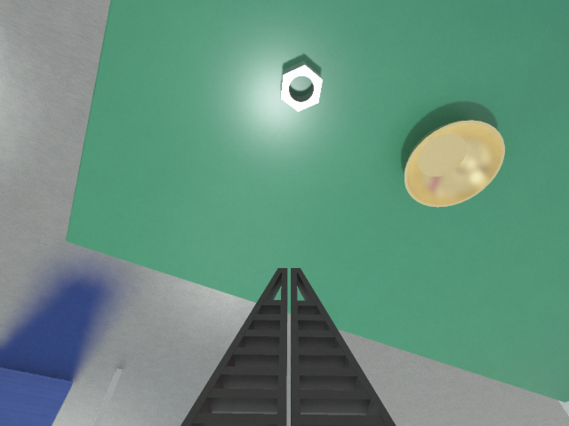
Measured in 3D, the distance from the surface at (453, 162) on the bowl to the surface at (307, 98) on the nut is 8 in.
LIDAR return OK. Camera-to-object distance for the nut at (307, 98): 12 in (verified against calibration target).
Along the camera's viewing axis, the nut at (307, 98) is 12 in out.
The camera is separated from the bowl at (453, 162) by 14 in.
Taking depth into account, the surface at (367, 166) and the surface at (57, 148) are 42 in apart.
